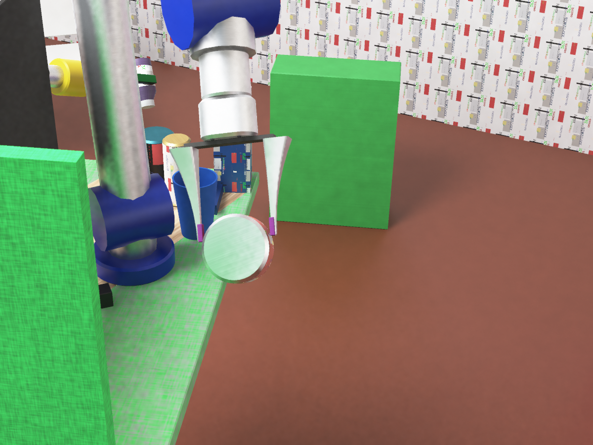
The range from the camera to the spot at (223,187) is 70.6 in.
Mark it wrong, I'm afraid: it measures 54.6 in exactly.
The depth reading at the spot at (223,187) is 54.6 in.
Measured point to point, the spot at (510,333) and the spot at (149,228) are 53.6 in apart.
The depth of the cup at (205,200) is 48.7 in.
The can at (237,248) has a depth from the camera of 33.7 in.
